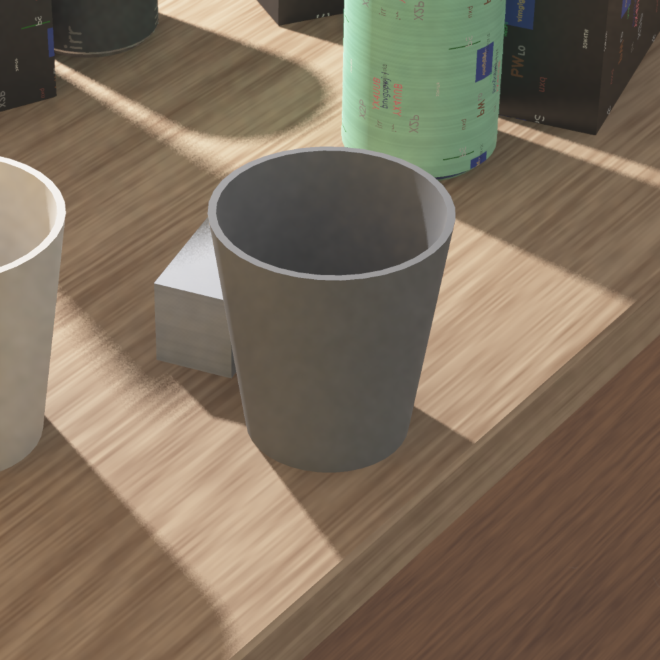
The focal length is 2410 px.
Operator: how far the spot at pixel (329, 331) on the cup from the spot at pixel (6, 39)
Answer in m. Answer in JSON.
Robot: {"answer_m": 0.313}
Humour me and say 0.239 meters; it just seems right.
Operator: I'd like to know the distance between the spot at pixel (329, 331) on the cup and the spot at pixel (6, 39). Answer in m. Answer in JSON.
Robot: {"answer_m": 0.313}
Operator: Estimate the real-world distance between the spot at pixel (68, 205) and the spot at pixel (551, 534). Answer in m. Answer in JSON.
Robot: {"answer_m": 1.185}
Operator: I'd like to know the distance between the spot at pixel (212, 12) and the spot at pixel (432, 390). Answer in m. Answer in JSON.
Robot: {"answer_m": 0.325}
